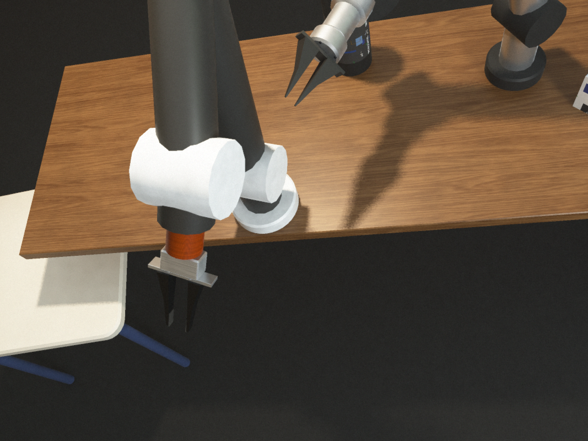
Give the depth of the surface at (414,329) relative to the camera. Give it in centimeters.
Its depth is about 154.2 cm.
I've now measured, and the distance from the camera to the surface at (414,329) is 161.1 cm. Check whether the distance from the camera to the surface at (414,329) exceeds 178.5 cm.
no
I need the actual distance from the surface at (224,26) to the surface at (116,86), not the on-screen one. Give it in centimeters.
Straight line: 73 cm.
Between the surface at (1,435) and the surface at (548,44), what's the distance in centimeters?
I get 190.8 cm.
